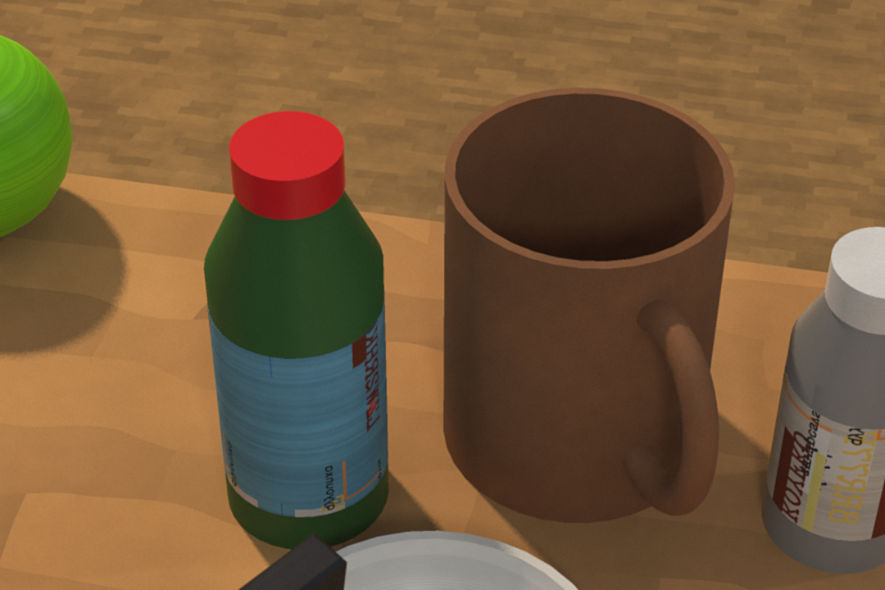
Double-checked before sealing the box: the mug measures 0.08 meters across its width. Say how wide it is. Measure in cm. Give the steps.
Physical span = 8.0 cm (given)
Answer: 8.0 cm
